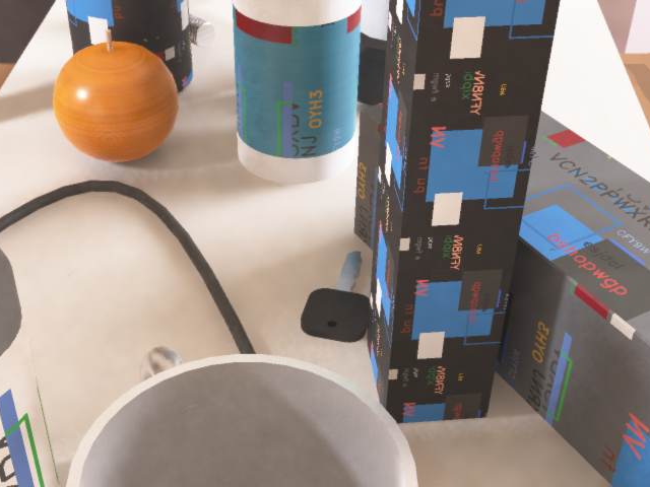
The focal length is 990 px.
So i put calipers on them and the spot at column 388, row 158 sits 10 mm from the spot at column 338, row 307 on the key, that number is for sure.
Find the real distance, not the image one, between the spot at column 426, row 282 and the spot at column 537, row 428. 8.3cm
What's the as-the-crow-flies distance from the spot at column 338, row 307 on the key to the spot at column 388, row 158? 10 mm can't be right. It looks like about 10.3cm.
